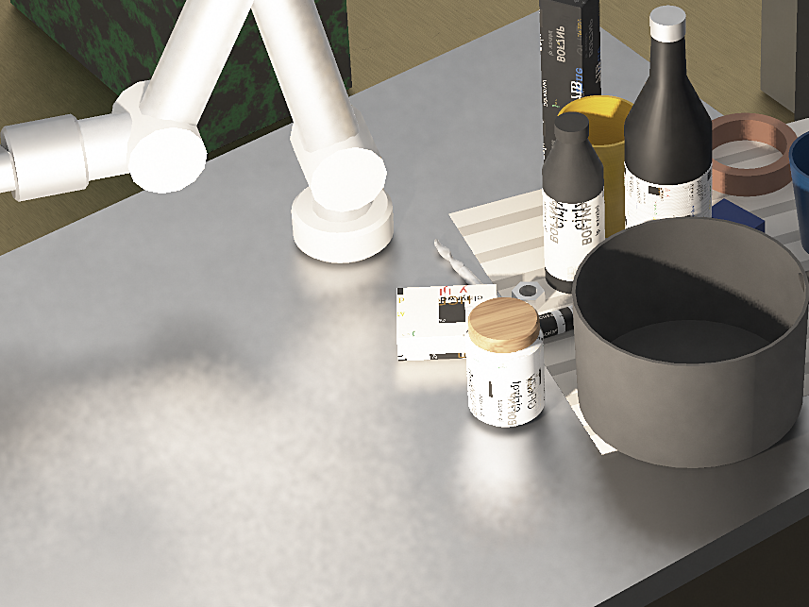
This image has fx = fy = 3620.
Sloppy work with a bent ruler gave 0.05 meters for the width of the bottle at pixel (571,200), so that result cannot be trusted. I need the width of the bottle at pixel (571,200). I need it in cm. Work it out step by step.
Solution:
Distance from the camera ≈ 317.9 cm
Edge pixels: (543, 203), (604, 202)
Apparent size = √((604 - 543)² + (203 - 202)²) = 61 px
True size = distance from the camera · apparent size / focal length = 317.9 · 61 / 3620 = 5.4 cm
